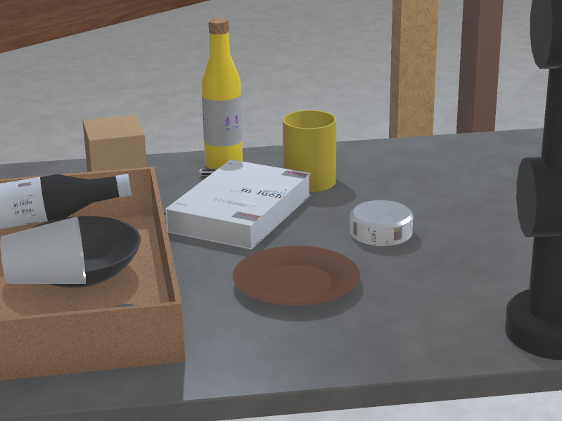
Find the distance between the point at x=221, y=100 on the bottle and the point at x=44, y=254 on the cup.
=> 0.51 m
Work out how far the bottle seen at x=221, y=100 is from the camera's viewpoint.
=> 1.77 m
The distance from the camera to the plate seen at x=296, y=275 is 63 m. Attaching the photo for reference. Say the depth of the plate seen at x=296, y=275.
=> That 63 m doesn't fit this picture. I'd estimate 1.49 m.
